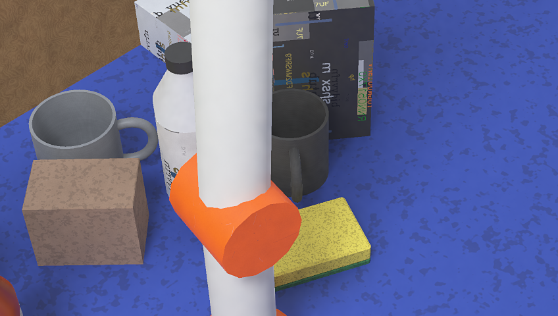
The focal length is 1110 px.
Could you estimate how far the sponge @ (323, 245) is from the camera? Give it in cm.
101.6 centimetres
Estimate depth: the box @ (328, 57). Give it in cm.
107 centimetres
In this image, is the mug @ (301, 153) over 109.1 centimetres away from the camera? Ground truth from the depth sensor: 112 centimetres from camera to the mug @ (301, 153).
yes
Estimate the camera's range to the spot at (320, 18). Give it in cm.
110.2 centimetres
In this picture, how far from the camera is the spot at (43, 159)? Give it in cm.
112.8 centimetres
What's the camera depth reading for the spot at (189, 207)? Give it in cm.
85.2 centimetres
